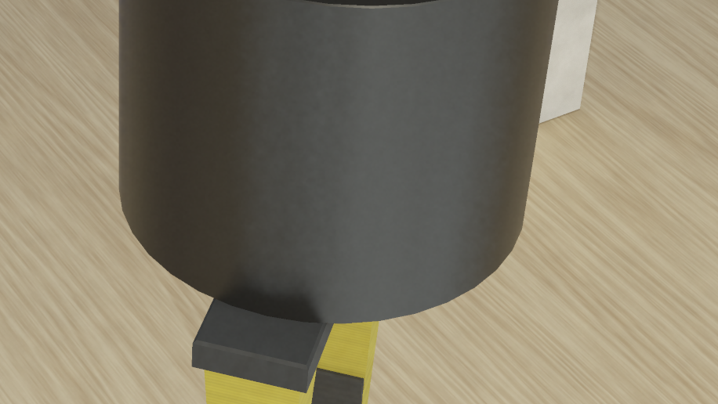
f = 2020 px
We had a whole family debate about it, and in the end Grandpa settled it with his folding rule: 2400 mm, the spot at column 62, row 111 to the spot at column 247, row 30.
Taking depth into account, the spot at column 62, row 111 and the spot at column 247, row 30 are 2400 mm apart.
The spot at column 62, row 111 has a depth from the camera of 2731 mm.
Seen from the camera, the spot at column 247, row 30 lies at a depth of 364 mm.
